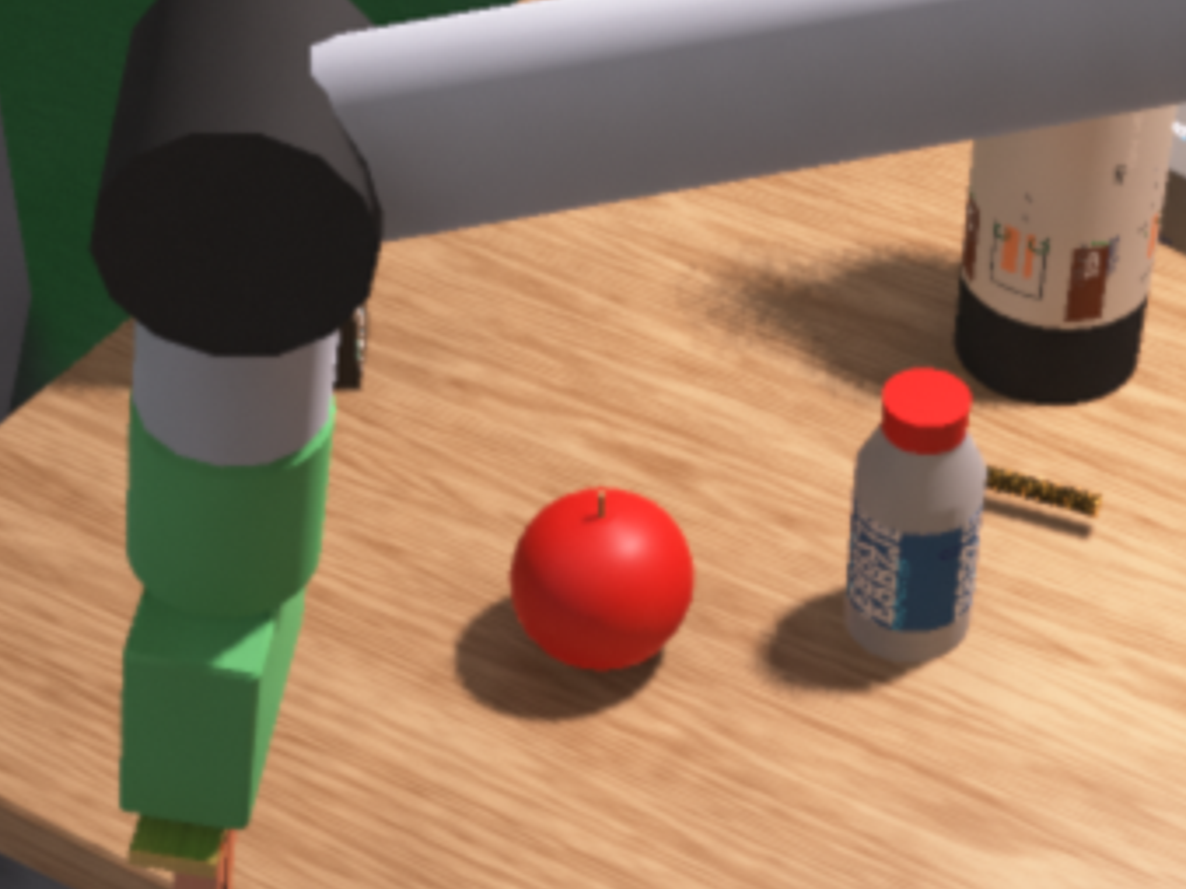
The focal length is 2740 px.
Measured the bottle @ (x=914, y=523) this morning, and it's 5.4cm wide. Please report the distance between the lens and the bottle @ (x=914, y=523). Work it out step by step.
Actual span ≈ 5.4 cm (from the question)
Endpoints: (851, 509), (980, 520)
Span in the image = sqrt((980 - 851)^2 + (520 - 509)^2) = 129 px
Depth = focal length * actual span / span in the image = 2740 * 5.4 / 129 = 114.7 cm
